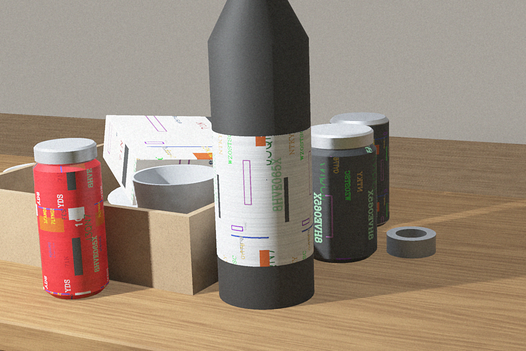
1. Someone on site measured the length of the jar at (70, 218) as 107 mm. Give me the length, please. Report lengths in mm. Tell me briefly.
107 mm.
